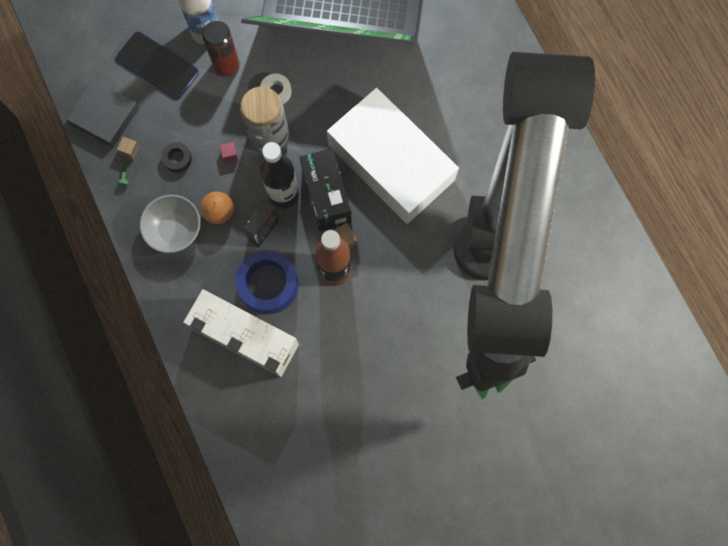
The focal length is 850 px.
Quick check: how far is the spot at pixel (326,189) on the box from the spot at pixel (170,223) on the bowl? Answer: approximately 314 millimetres
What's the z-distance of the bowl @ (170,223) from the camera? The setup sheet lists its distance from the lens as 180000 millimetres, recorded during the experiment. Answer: Roughly 1633 millimetres. The 180000 millimetres figure must have the wrong number or unit.
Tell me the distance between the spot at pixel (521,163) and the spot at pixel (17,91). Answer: approximately 1754 millimetres
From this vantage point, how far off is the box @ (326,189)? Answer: approximately 1572 millimetres
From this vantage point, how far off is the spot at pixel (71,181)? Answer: approximately 2298 millimetres
